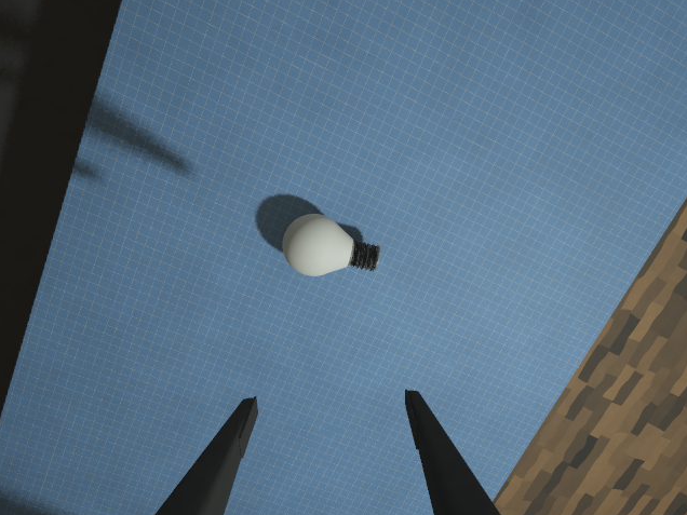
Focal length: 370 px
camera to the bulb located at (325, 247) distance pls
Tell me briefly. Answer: It's 307 mm away.
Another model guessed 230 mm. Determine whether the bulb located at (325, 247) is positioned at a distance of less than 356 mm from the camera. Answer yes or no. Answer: Yes
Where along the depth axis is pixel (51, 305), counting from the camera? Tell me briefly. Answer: 371 mm or so.
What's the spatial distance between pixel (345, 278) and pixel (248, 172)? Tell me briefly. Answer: It's about 137 mm.
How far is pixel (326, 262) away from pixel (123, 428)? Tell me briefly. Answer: They're about 301 mm apart.
